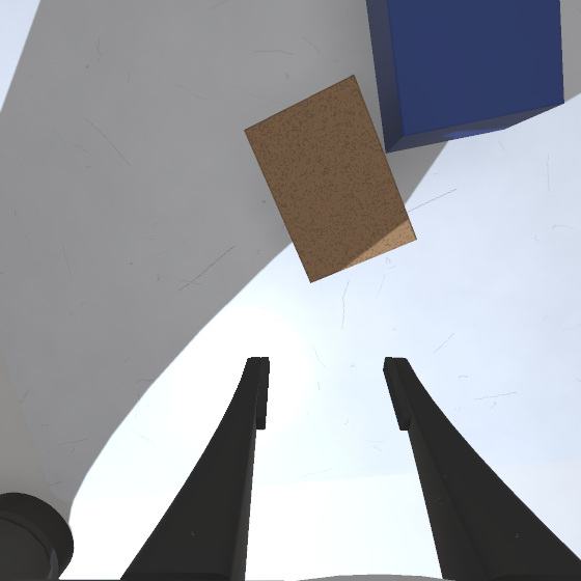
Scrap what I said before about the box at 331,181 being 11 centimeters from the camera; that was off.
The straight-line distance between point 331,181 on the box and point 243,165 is 11 centimeters.
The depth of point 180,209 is 26 centimeters.
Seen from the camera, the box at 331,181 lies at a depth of 16 centimeters.
